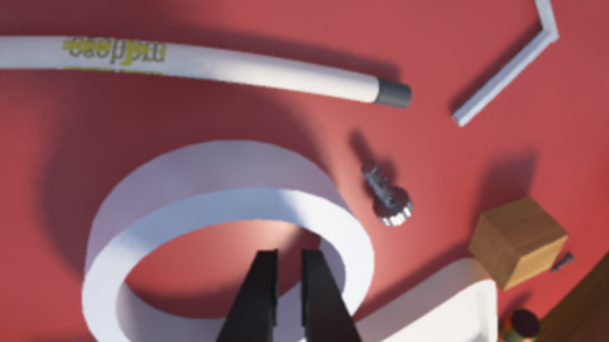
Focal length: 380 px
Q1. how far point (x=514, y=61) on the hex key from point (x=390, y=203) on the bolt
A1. About 7 cm.

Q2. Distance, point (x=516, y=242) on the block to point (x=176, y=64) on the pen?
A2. About 15.5 cm.

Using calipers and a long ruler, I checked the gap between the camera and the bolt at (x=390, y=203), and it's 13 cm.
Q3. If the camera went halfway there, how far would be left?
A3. 6.5 cm.

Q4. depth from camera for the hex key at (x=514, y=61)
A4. About 12.1 cm.

